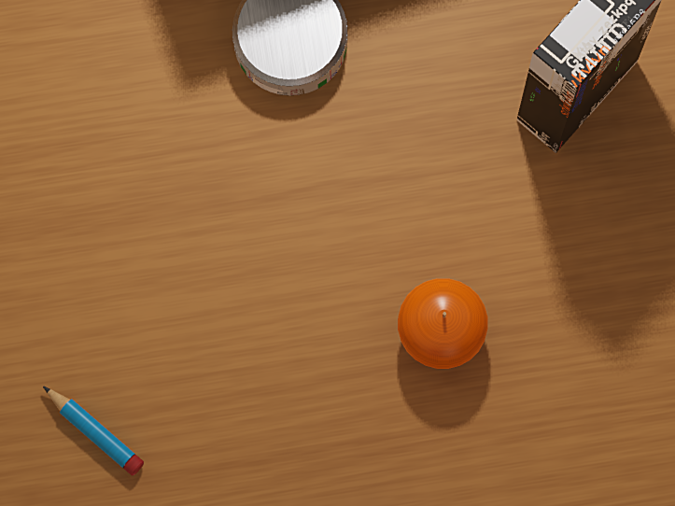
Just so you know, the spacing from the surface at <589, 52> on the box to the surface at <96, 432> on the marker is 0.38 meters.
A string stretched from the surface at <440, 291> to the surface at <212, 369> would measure 0.15 meters.
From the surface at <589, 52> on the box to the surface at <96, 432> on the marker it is 0.38 meters.
